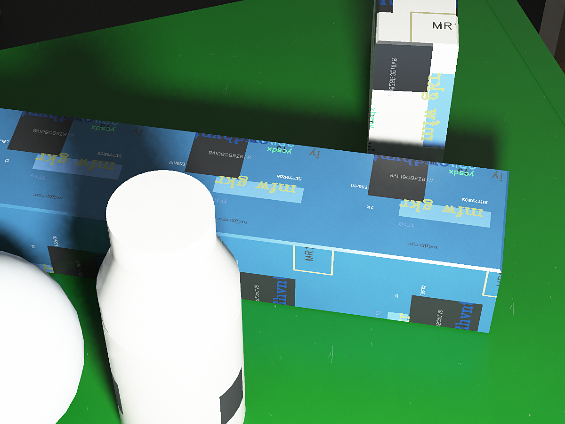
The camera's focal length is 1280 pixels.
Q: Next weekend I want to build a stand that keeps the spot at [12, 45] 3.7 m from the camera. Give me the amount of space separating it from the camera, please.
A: about 2.636 m
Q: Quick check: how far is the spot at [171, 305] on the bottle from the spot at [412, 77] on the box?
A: about 0.147 m
